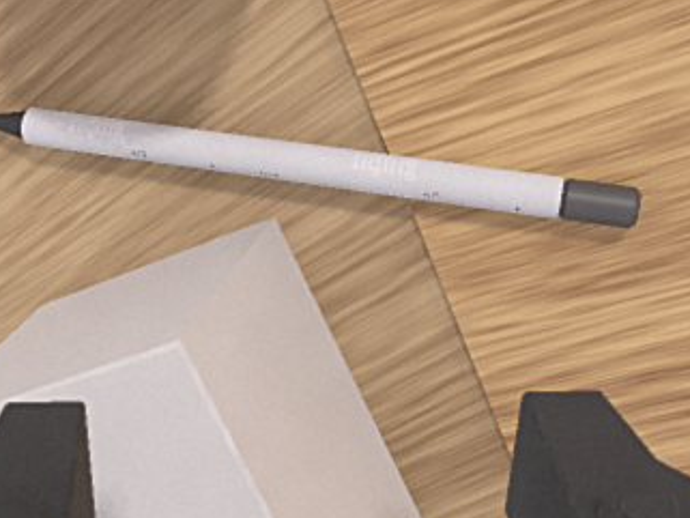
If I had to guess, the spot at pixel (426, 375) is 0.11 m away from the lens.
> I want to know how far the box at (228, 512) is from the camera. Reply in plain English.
The z-distance from the camera to the box at (228, 512) is 0.178 m.
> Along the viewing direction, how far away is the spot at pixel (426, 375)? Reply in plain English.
Along the camera's viewing axis, the spot at pixel (426, 375) is 0.228 m out.
